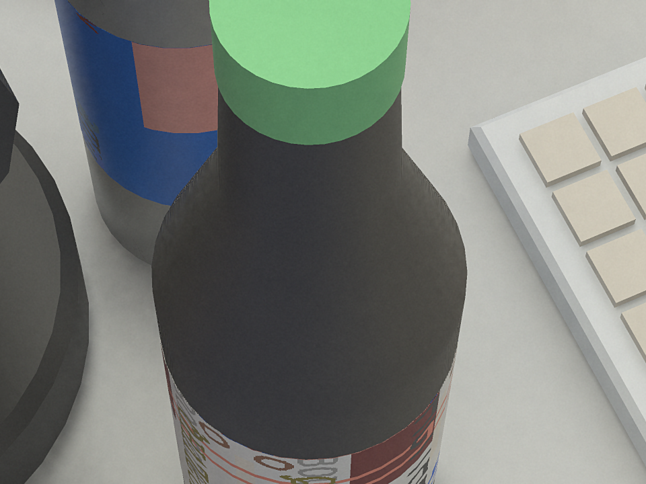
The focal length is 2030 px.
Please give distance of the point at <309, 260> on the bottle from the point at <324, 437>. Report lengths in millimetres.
51 millimetres
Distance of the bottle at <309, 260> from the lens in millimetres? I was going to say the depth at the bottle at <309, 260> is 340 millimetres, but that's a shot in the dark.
343 millimetres
